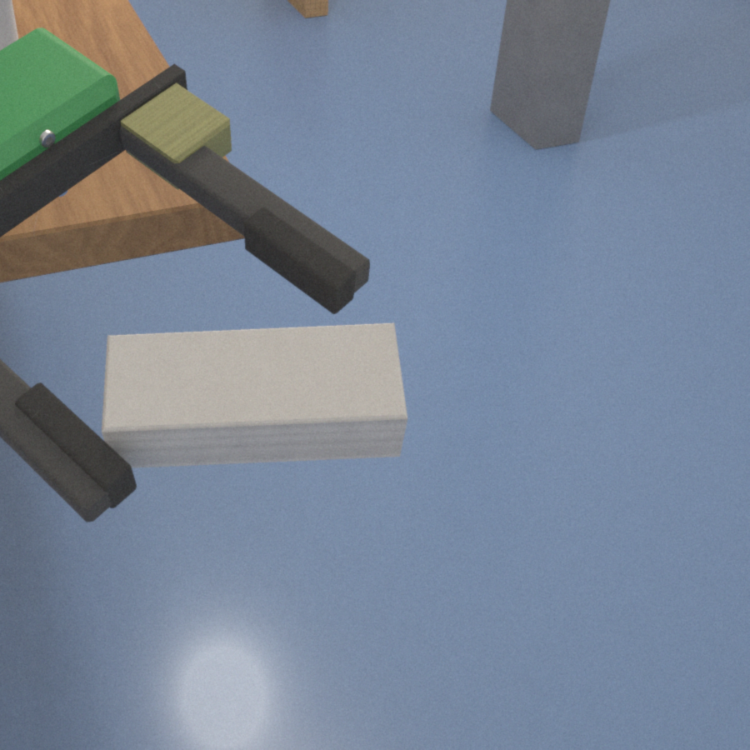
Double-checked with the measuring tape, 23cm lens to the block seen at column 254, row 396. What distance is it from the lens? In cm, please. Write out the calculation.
Depth: about 23.0 cm, as given
There's nothing to calculate: the depth is 23.0 cm.
